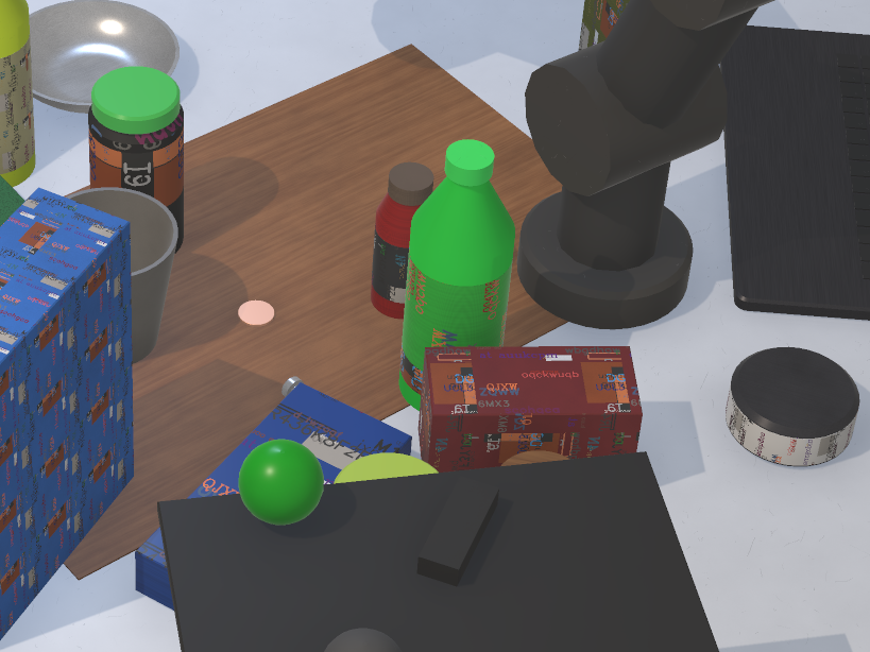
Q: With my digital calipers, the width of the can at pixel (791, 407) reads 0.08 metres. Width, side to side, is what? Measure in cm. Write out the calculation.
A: Actual size = 8.0 cm (given)
Answer: 8.0 cm
